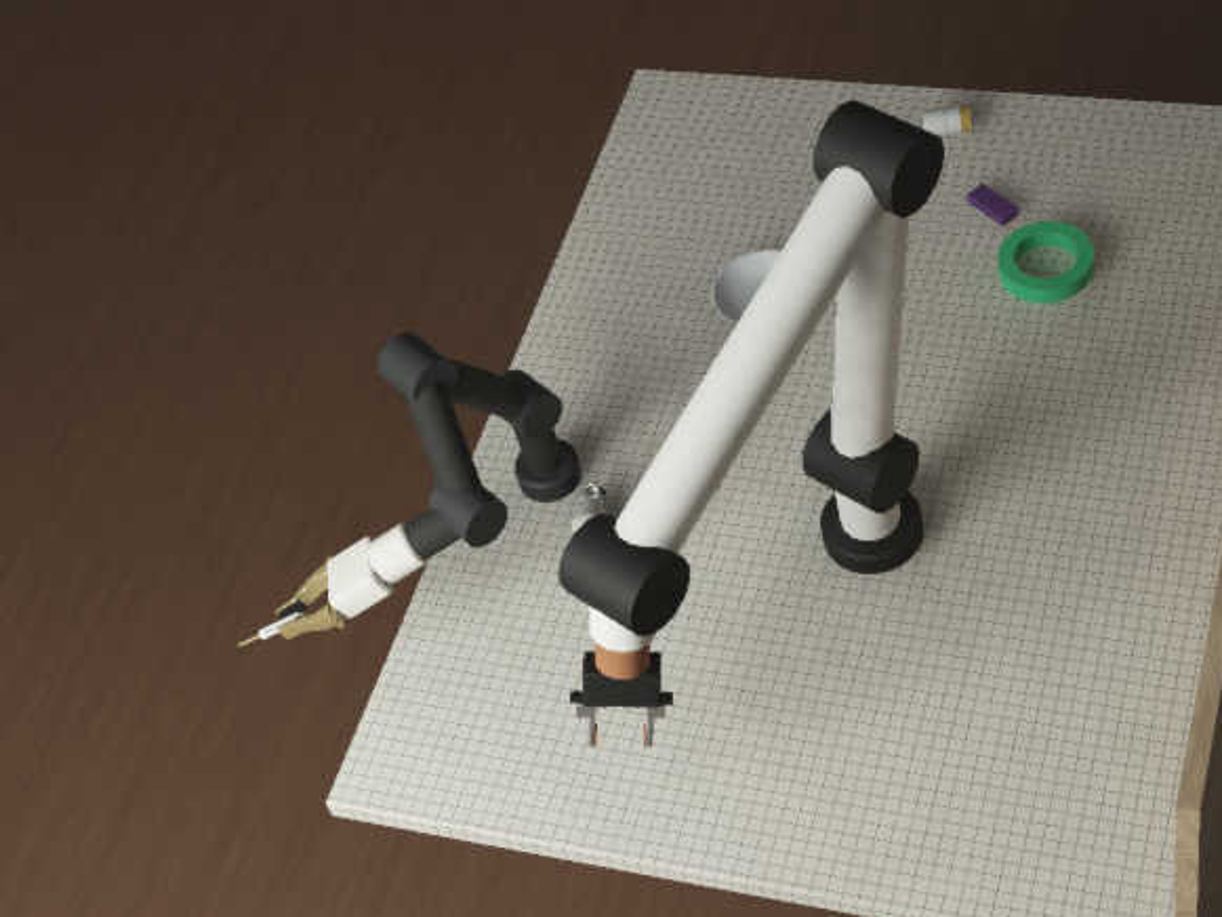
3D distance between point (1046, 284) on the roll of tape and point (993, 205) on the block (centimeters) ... 16
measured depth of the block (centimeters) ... 276
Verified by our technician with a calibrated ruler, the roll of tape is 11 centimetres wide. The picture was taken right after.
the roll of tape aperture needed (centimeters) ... 11
